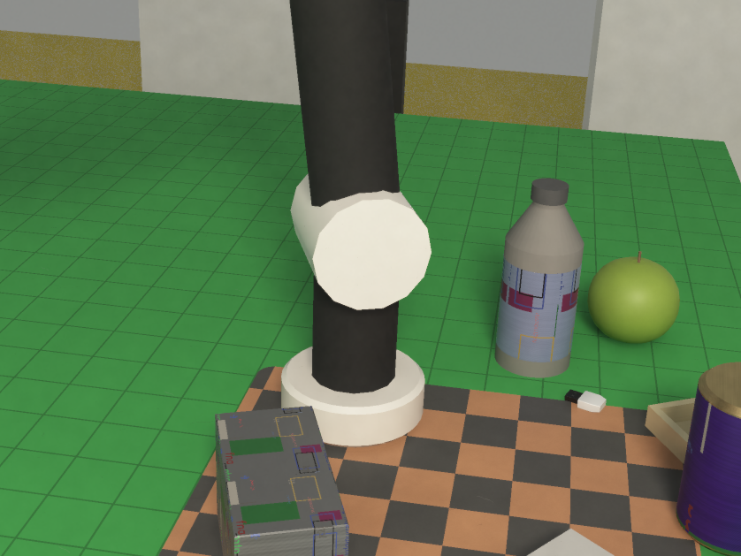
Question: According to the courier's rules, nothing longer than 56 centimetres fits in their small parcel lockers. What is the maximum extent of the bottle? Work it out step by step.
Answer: Distance: about 91.4 cm
Endpoints: (531, 377), (550, 179)
Size in the image = sqrt((550 - 531)^2 + (377 - 179)^2) = 199 px
Focal length: about 1110 px
True size = distance * size in the image / focal length = 91.4 * 199 / 1110 = 16.4 cm
